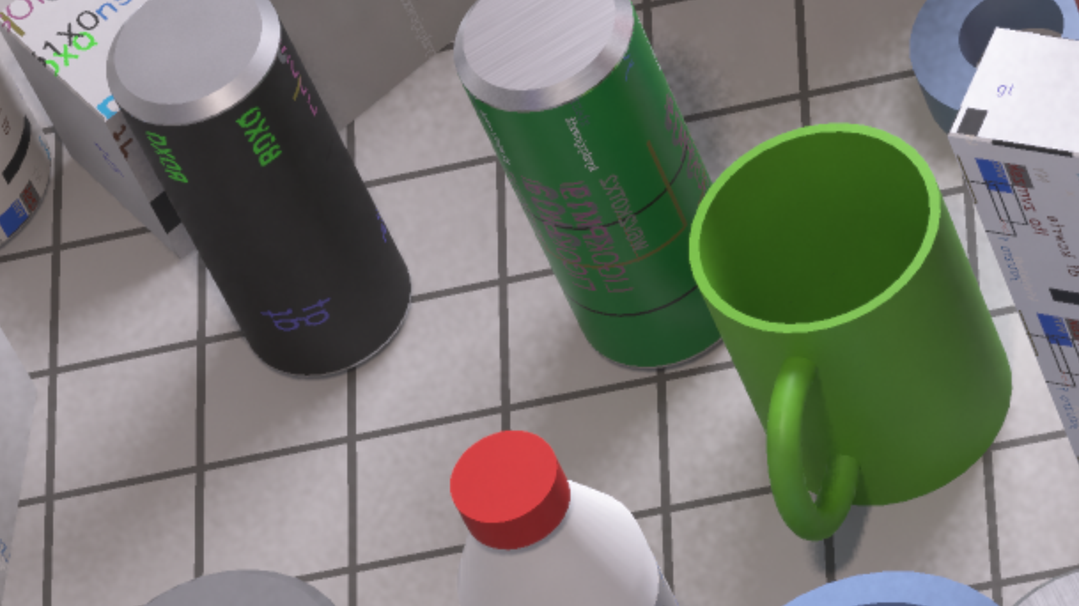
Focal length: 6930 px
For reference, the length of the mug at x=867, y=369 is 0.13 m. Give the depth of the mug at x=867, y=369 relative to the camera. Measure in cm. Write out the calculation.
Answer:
Real size ≈ 13.0 cm (from the question)
Endpoints: (774, 137), (918, 497)
Apparent size = sqrt((918 - 774)^2 + (497 - 137)^2) = 388 px
Depth = focal length * real size / apparent size = 6930 * 13.0 / 388 = 232.2 cm
